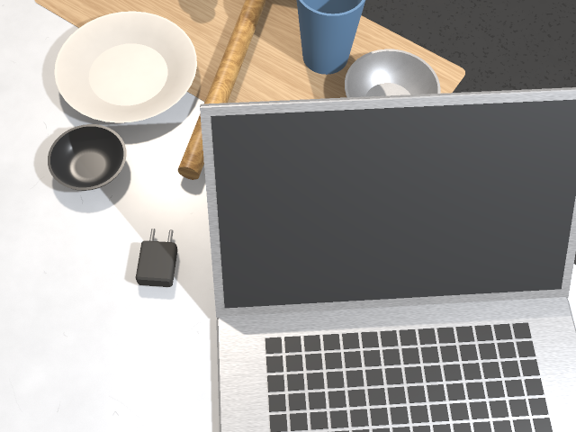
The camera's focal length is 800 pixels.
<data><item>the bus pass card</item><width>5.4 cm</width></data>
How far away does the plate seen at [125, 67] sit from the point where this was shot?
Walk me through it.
Real size ≈ 16.4 cm
Edge pixels: (55, 67), (196, 67)
Size in pixels = 196 − 55 = 141 px
Distance from the camera = focal length × real size / size in pixels = 800 × 16.4 / 141 = 93.0 cm
